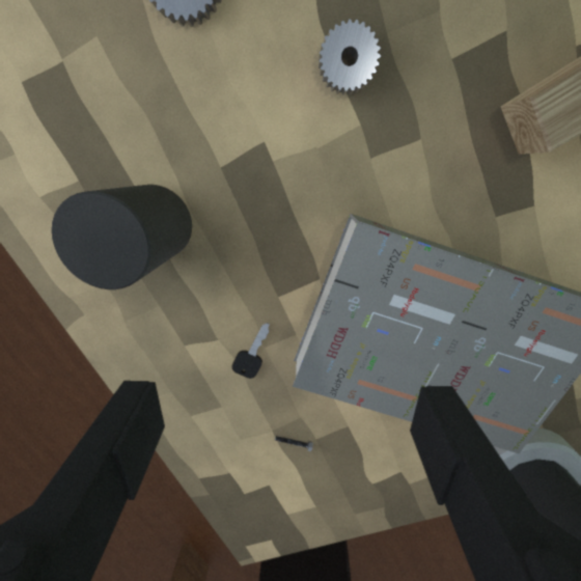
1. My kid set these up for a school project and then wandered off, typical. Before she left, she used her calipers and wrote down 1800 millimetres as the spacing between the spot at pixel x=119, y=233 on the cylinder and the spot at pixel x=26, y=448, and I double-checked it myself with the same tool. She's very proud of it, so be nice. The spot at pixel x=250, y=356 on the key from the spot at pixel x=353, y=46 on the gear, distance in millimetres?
About 198 millimetres.
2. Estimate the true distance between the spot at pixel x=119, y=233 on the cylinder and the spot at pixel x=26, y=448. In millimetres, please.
1800 millimetres.
